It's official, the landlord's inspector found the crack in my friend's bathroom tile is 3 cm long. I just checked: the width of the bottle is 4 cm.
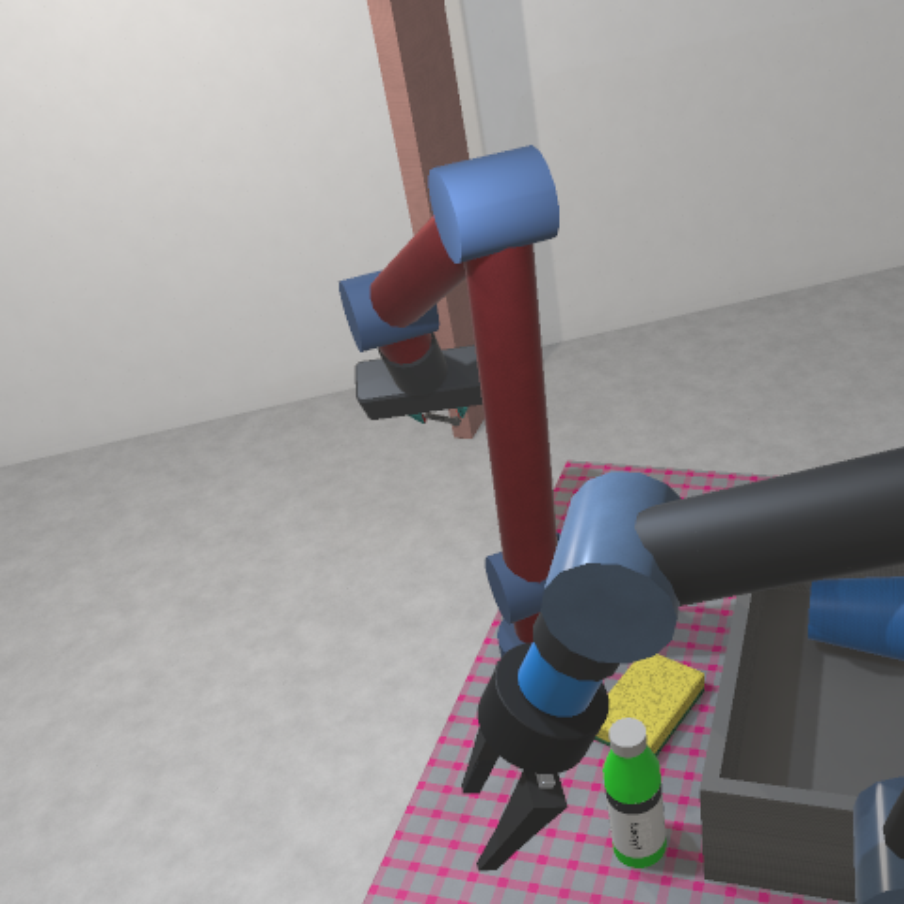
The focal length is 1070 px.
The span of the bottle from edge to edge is 4 cm.
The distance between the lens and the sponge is 93 cm.
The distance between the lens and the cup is 93 cm.
